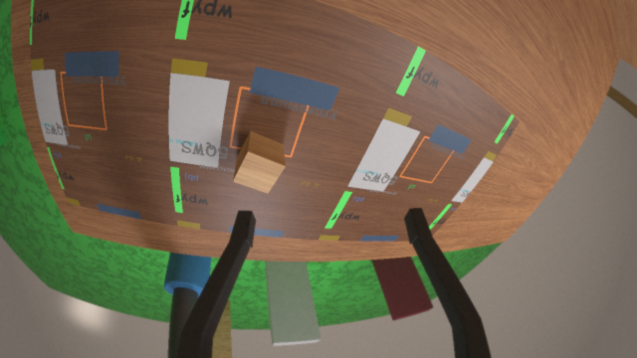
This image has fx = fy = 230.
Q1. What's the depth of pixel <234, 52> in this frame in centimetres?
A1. 15.3

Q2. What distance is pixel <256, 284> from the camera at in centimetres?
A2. 227.9

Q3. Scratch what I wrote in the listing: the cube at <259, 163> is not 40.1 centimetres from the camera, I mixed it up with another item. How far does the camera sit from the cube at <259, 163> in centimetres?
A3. 18.5

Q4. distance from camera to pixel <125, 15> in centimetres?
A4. 10.5

